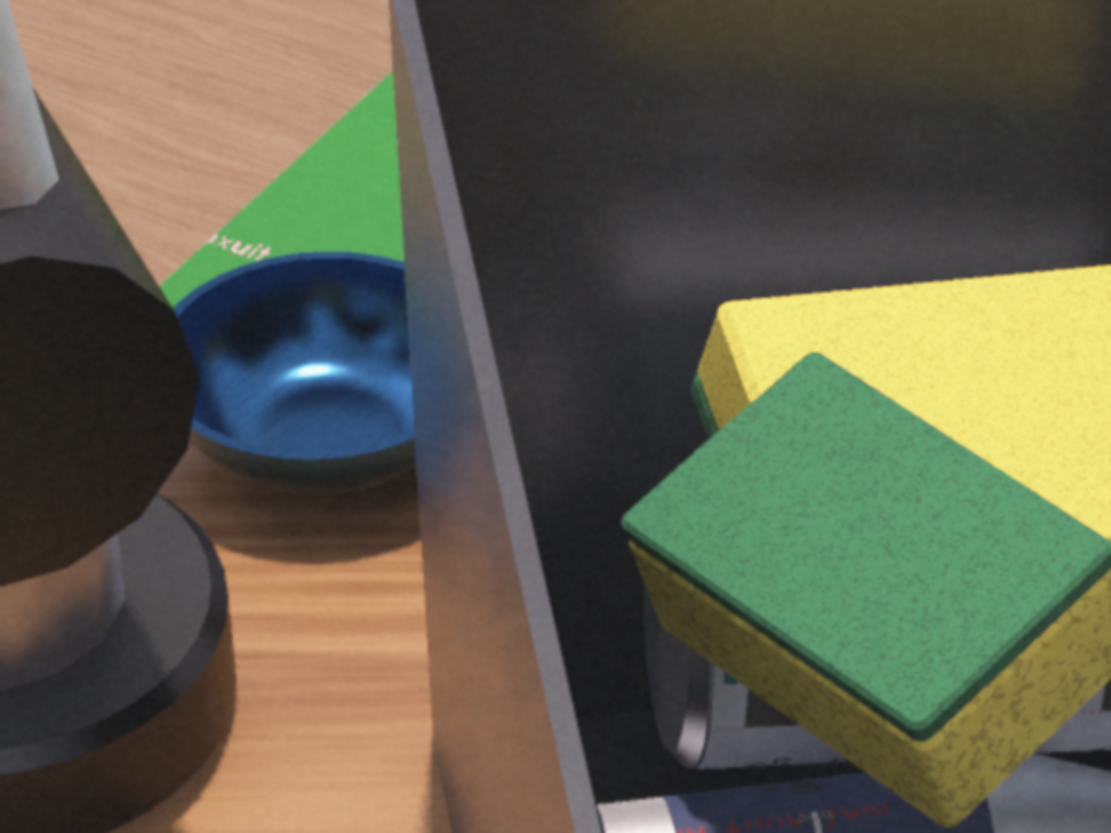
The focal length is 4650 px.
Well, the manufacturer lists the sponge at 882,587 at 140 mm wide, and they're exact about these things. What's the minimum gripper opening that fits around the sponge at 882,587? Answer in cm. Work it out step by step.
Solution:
Real span = 14.0 cm (given)
There's nothing to calculate: the width is 14.0 cm.
